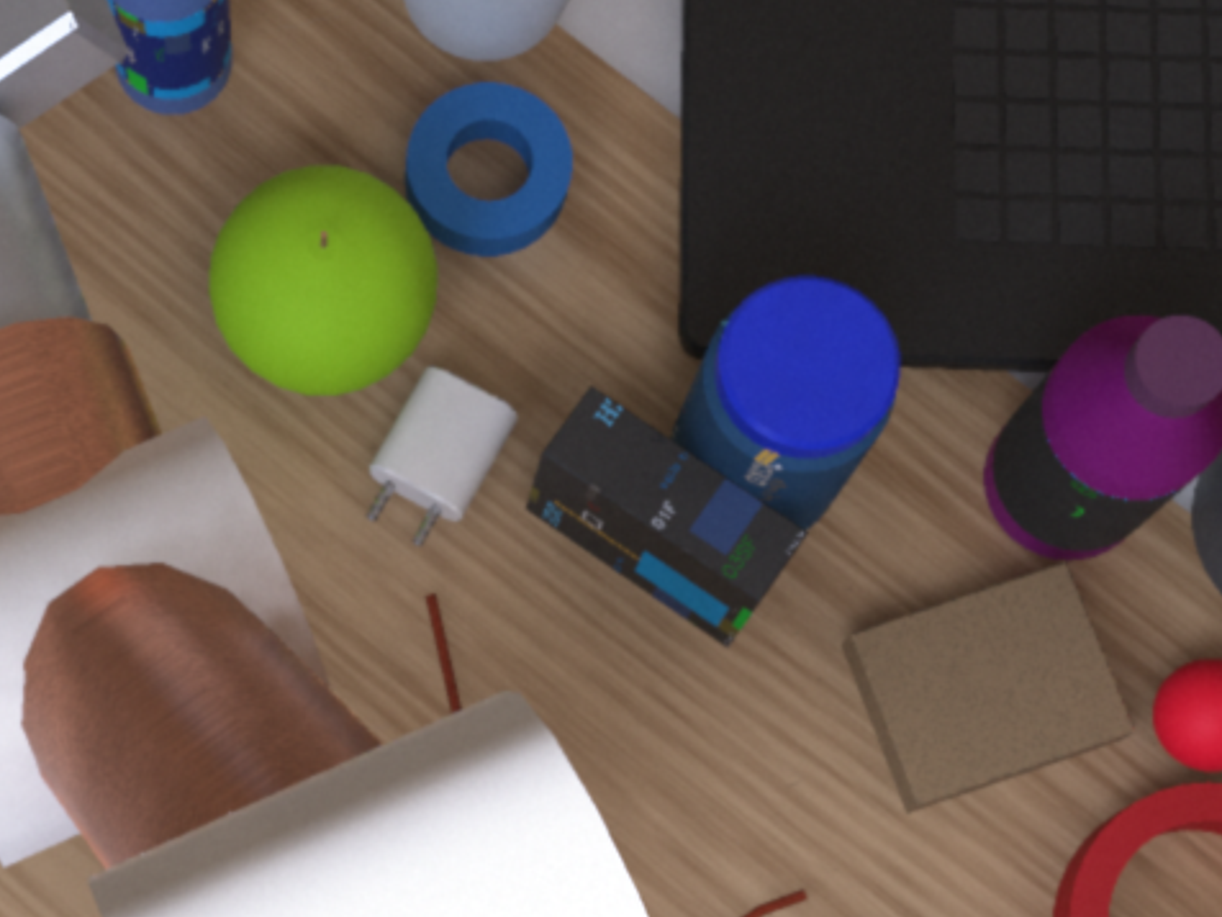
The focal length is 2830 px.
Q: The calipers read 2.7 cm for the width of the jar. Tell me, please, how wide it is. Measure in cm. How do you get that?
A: True size ≈ 2.7 cm (your figure)
No estimate is needed, so the answer is 2.7 cm.
